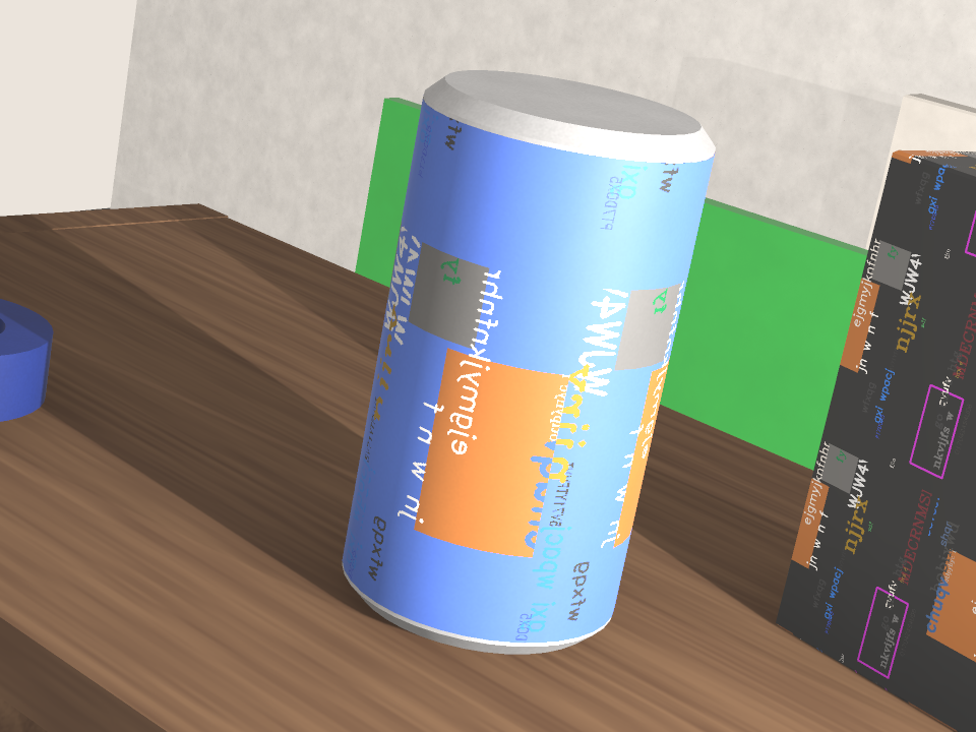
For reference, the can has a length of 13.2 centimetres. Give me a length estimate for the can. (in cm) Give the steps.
True size ≈ 13.2 cm (as stated)
There's nothing to calculate: the length is 13.2 cm.
